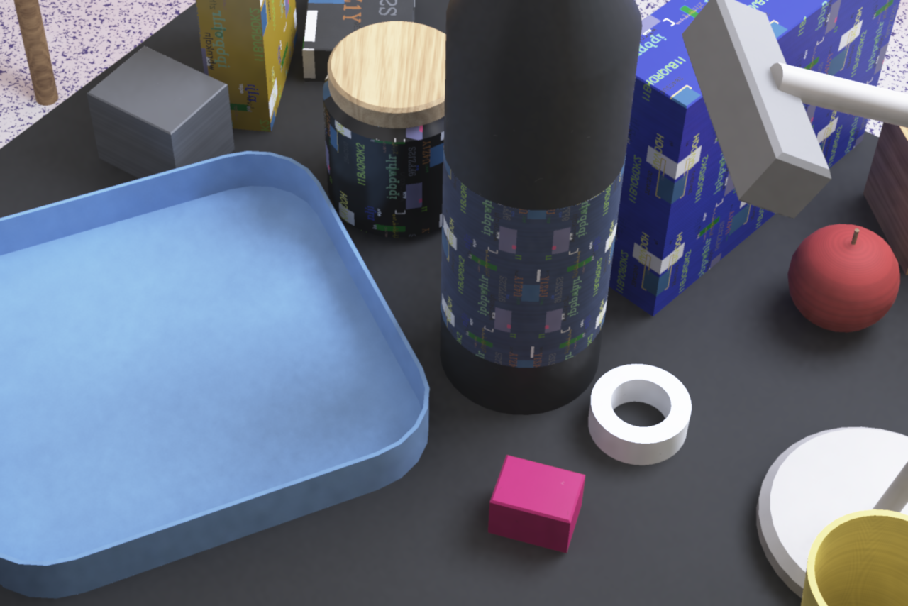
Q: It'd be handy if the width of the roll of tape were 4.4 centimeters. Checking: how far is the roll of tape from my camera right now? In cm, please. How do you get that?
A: True span: about 5.1 cm
Edge pixels: (590, 404), (687, 424)
Apparent span = sqrt((687 - 590)^2 + (424 - 404)^2) = 99 px
Focal length: about 1680 px
Depth = focal length * true span / apparent span = 1680 * 5.1 / 99 = 86.5 cm
